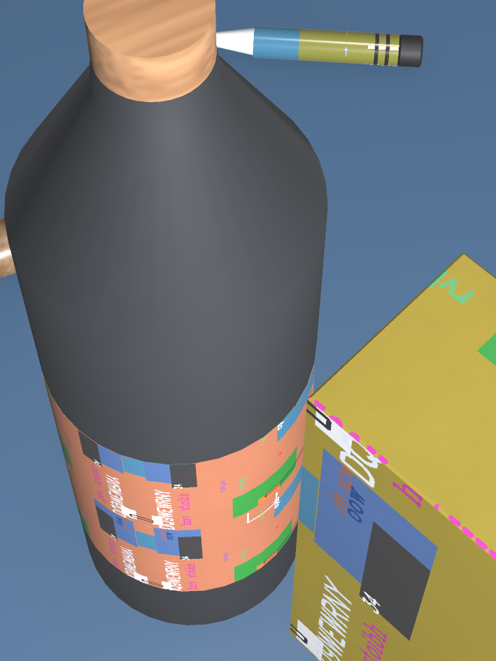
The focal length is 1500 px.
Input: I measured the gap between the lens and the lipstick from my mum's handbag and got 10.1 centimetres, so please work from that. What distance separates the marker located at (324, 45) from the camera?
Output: approx. 71.5 centimetres
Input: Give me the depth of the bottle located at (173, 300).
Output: approx. 38.1 centimetres
